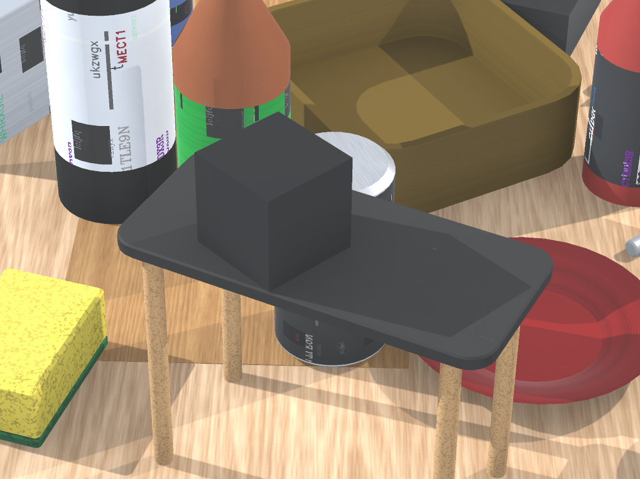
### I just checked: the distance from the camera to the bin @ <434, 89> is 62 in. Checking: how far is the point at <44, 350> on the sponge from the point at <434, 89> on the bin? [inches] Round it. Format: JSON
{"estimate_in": 19}

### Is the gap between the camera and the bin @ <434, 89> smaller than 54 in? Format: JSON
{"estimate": false}

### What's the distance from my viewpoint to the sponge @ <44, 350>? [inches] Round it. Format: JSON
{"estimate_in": 49}

